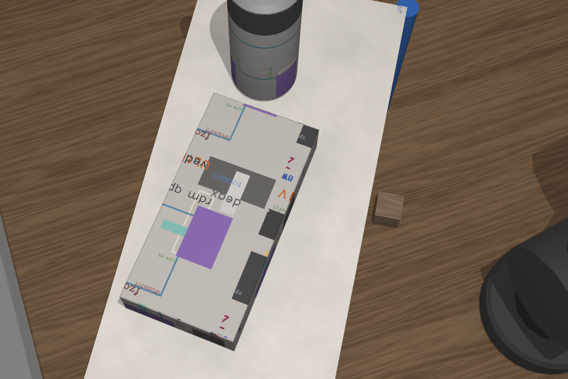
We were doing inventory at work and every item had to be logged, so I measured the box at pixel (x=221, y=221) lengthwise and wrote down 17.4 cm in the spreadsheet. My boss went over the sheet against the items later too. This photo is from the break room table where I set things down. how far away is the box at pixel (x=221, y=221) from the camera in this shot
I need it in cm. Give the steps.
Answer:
Real span = 17.4 cm (from the question)
Endpoints: (175, 327), (263, 110)
Span in the image = sqrt((263 - 175)**2 + (327 - 110)**2) = 234 px
Focal length ~ 880 px
Depth = focal length * real span / span in the image = 880 * 17.4 / 234 = 65.4 cm
